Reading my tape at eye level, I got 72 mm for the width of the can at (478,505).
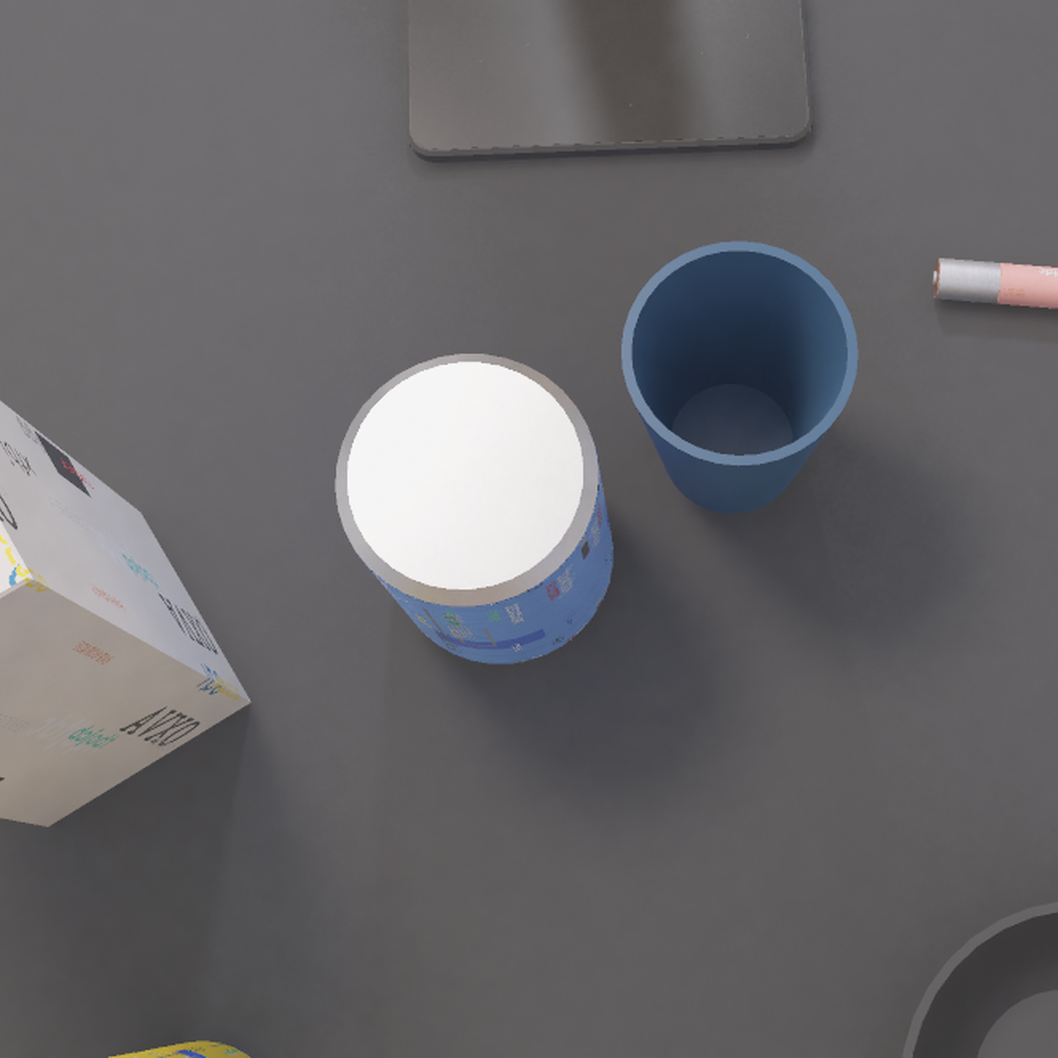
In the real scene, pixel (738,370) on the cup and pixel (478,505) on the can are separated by 141 mm, point to point.
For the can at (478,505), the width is 72 mm.
